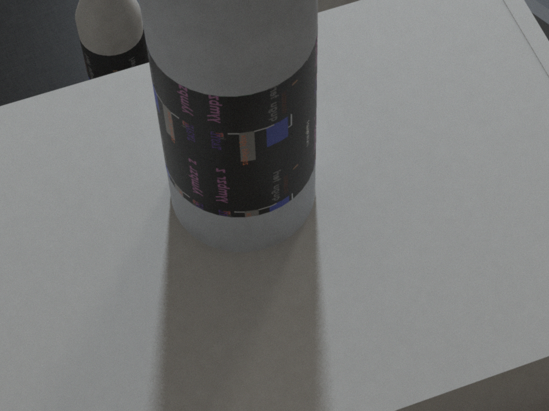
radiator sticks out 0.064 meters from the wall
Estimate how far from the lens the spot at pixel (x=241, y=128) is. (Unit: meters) 0.675 meters
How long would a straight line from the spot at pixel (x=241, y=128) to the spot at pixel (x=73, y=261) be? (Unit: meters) 0.164 meters
